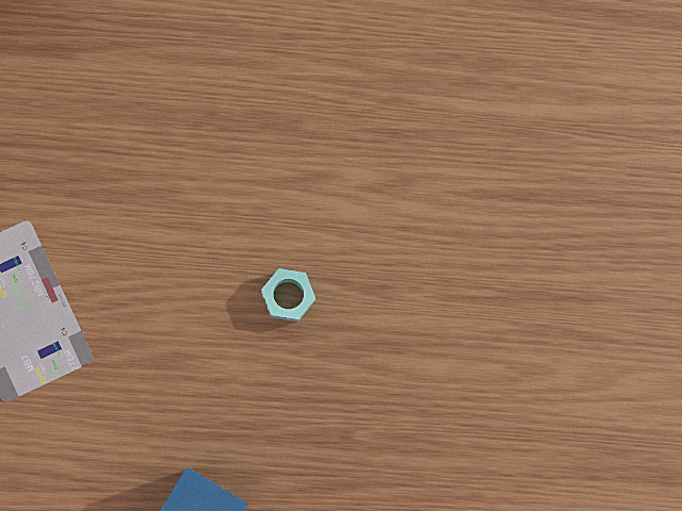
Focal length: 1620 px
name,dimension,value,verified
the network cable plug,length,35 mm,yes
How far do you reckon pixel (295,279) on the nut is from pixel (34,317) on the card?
Close to 143 mm.

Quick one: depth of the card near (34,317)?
Around 877 mm.

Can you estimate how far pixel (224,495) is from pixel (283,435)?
Just about 57 mm.

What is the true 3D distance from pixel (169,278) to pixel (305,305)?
I get 76 mm.

